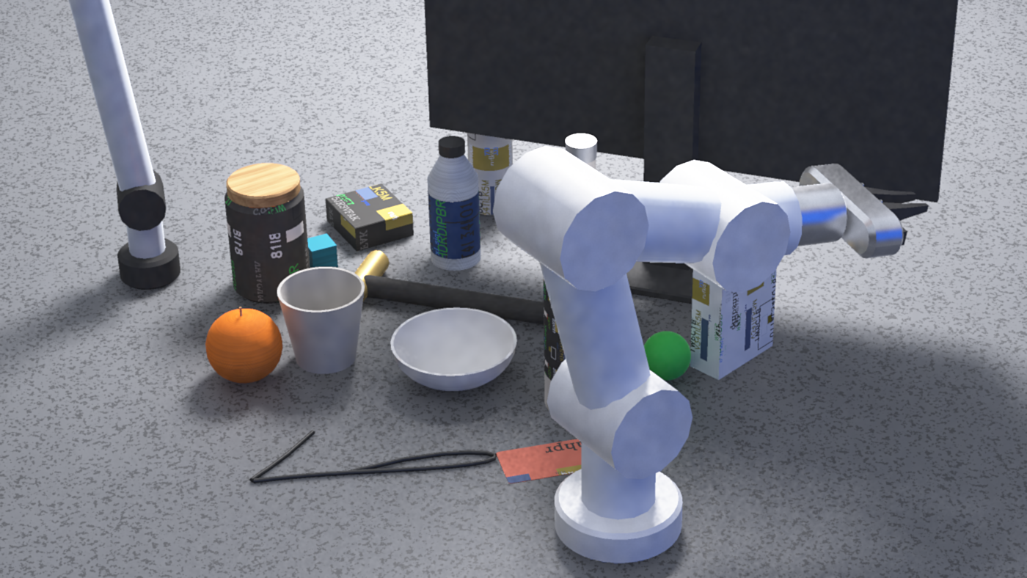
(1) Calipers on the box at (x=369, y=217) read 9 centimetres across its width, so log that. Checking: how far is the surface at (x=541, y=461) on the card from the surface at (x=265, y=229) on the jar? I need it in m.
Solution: I get 0.44 metres.
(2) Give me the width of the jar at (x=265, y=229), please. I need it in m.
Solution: 0.09 metres
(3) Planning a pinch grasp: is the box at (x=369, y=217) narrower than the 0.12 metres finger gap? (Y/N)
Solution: Y
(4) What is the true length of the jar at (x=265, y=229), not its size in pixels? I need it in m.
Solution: 0.16 metres.
